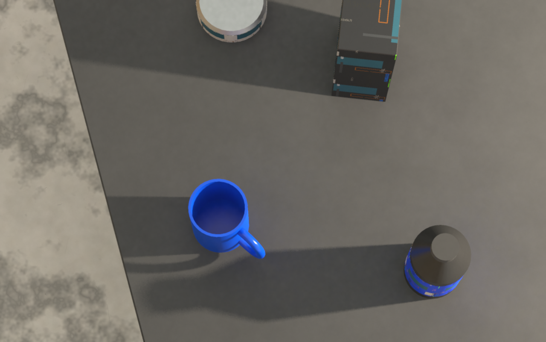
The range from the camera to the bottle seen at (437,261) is 1.68 m.
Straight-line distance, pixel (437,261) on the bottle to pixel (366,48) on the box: 0.24 m.
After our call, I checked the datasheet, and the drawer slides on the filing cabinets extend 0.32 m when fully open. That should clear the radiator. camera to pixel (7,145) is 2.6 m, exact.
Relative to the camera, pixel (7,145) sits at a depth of 2.6 m.
